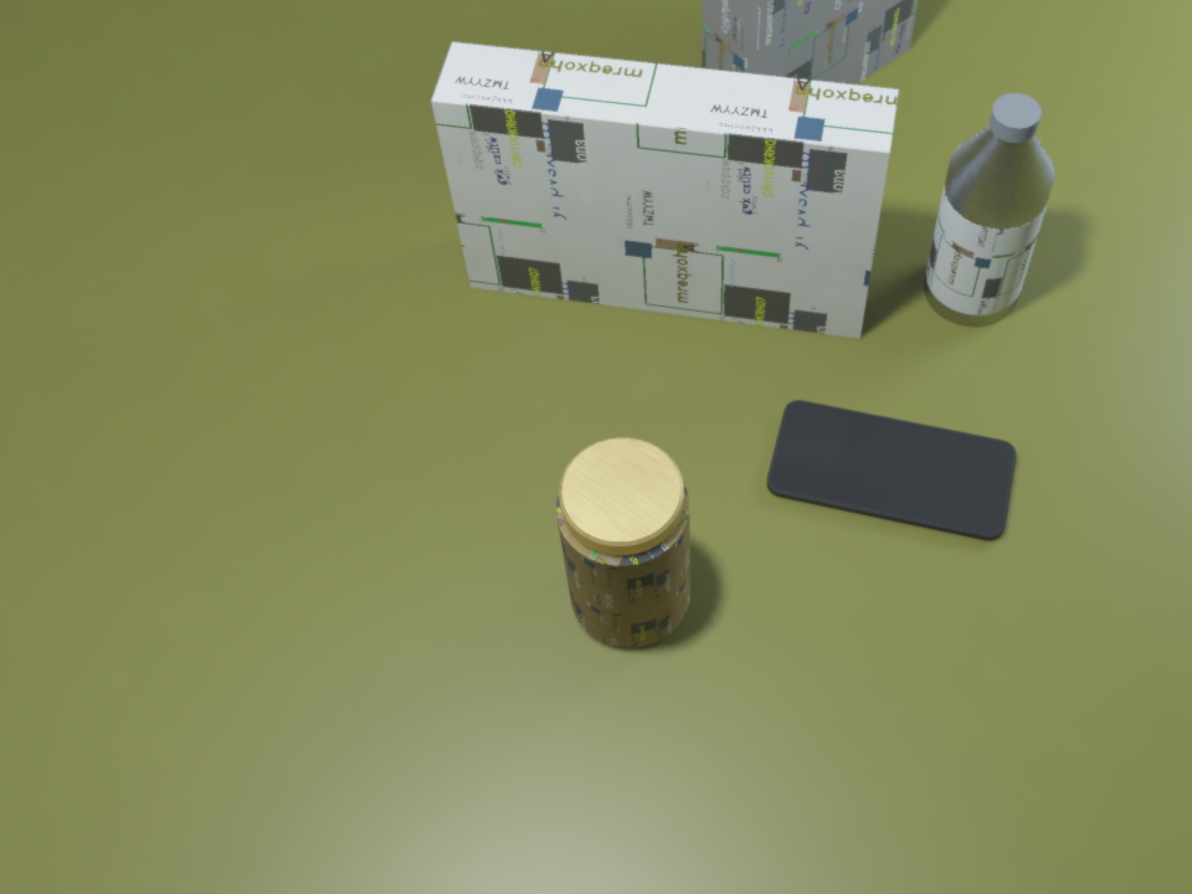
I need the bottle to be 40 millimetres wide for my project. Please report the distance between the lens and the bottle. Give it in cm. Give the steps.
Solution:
Actual size ~ 6.7 cm
Edges: (943, 195), (1041, 224)
Size in pixels = sqrt((1041 - 943)**2 + (224 - 195)**2) = 102 px
Focal length ~ 1500 px
Distance = focal length * actual size / size in pixels = 1500 * 6.7 / 102 = 98.5 cm
